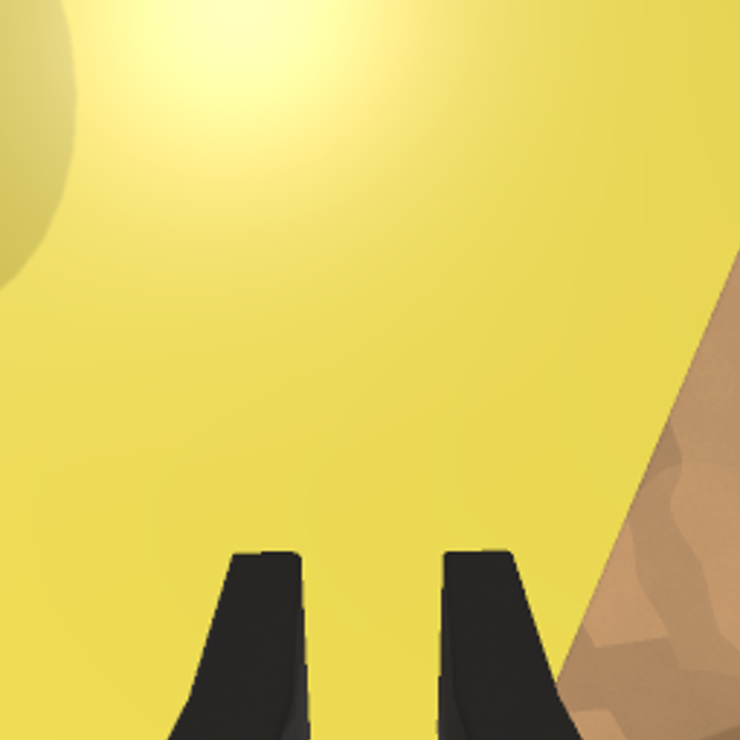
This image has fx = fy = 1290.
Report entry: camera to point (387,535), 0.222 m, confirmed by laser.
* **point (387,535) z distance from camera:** 0.222 m
